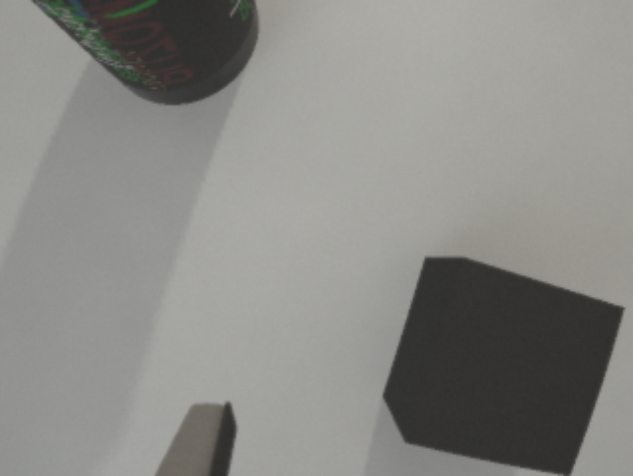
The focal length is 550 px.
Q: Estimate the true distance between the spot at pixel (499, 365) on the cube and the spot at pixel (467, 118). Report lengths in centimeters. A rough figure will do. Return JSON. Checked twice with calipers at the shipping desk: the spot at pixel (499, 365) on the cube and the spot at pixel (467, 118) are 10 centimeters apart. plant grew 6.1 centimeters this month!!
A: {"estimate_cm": 10}
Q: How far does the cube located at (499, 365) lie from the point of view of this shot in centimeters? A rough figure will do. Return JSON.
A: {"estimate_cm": 14}
